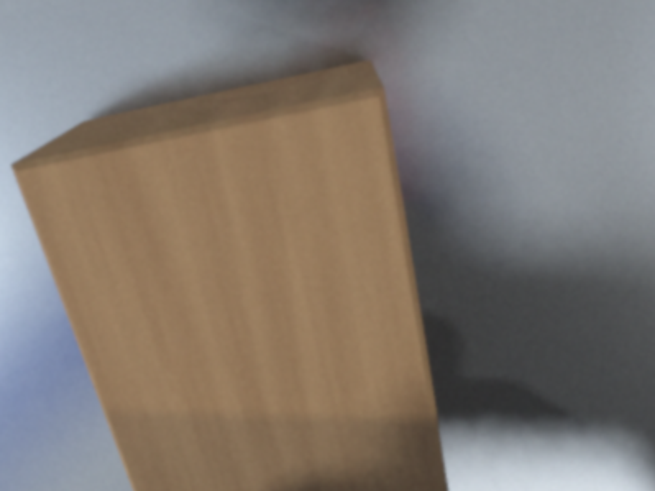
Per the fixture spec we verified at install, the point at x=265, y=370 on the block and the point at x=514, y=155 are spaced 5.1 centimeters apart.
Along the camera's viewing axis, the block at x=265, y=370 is 9.1 centimeters out.
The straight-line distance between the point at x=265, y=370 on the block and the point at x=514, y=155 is 5.1 centimeters.
